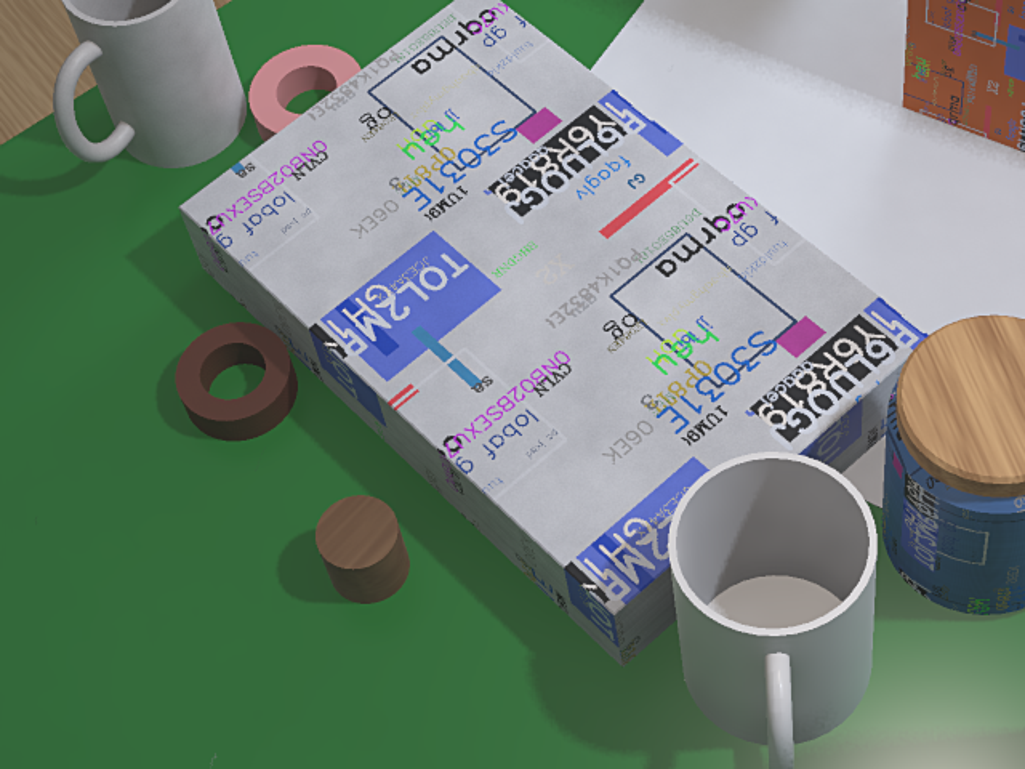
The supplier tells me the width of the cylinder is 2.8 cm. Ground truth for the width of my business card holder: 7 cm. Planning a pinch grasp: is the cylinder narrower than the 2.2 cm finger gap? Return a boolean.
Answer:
false
